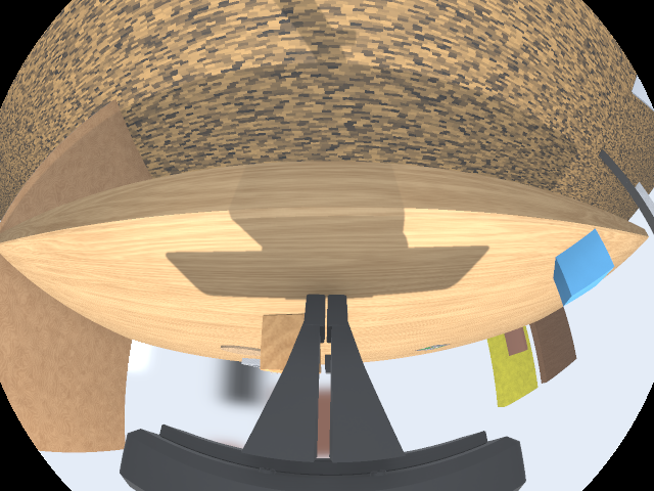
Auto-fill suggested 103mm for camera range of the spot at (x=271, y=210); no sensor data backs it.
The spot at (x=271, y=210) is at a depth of 67mm.
